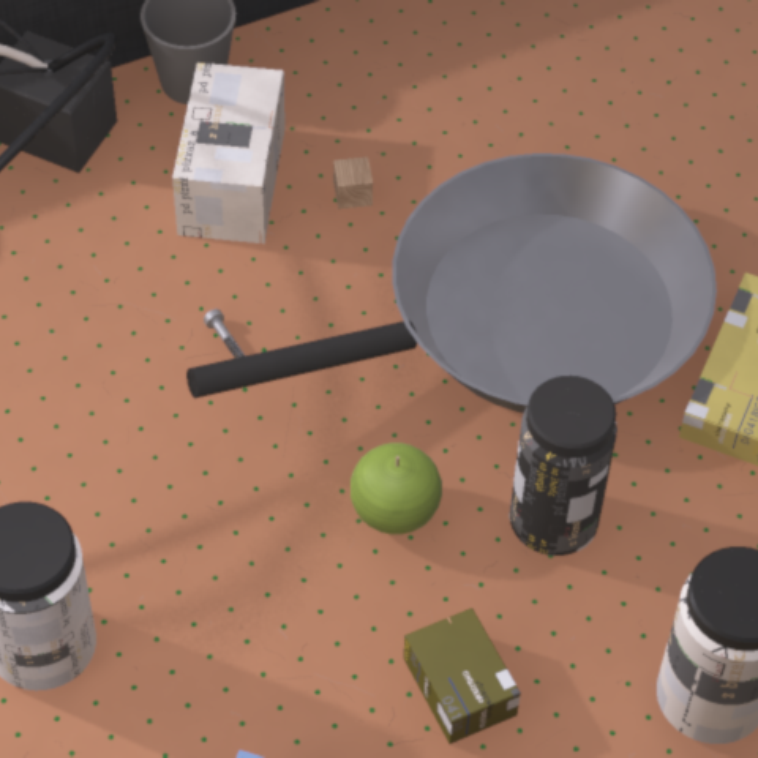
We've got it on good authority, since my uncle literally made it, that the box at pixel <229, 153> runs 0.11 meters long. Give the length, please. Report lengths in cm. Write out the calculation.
True size = 11.0 cm (as stated)
So the length is 11.0 cm.
